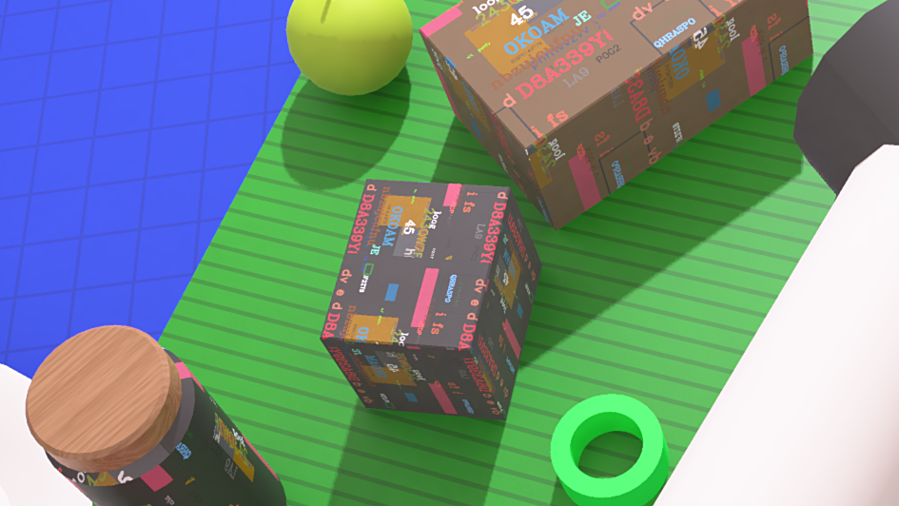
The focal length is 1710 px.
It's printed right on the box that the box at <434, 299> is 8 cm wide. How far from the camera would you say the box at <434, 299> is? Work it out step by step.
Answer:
Real size ≈ 8.0 cm, as given
Edges: (338, 274), (529, 319)
Apparent size = √((529 − 338)² + (319 − 274)²) = 196 px
Depth = focal length × real size / apparent size = 1710 × 8.0 / 196 = 69.8 cm
